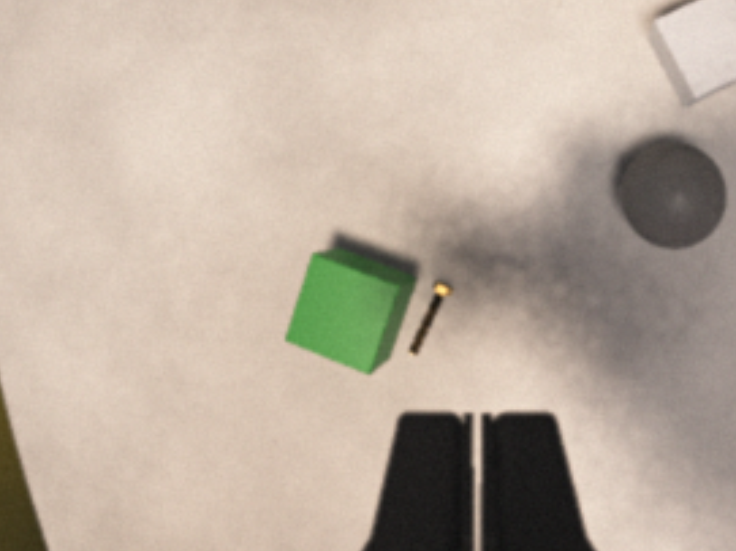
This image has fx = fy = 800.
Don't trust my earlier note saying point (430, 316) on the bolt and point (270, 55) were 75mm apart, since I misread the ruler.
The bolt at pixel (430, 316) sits 342mm from the camera.
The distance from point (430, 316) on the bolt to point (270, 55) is 140mm.
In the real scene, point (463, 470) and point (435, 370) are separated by 246mm, point to point.
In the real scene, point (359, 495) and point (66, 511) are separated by 173mm, point to point.
